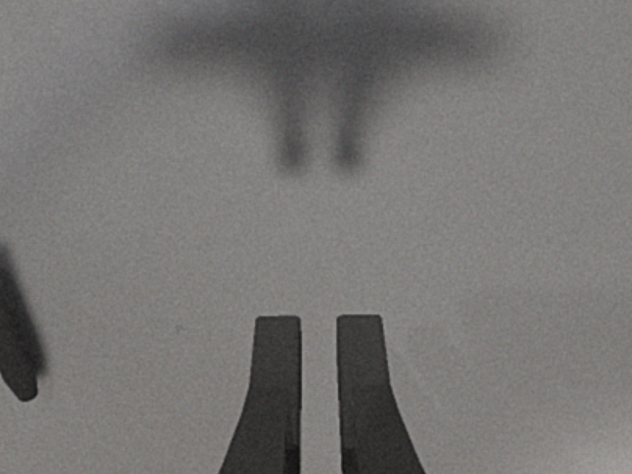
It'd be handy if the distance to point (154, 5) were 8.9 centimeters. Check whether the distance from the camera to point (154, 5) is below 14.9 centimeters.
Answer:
yes
